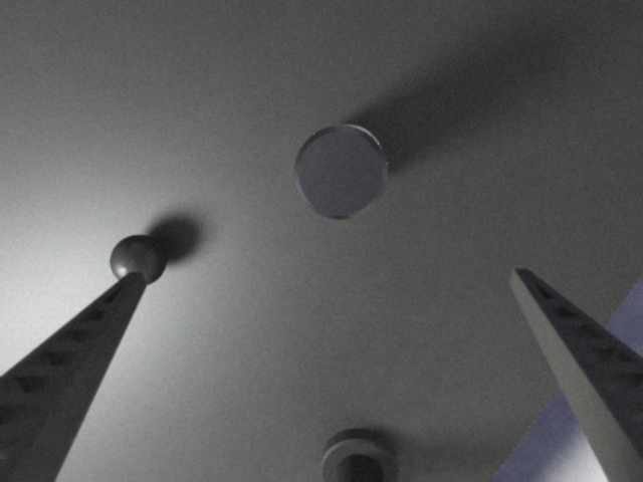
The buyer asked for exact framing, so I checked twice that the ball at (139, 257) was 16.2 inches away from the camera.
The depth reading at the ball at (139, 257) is 16.2 inches.
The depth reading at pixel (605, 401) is 3.1 inches.
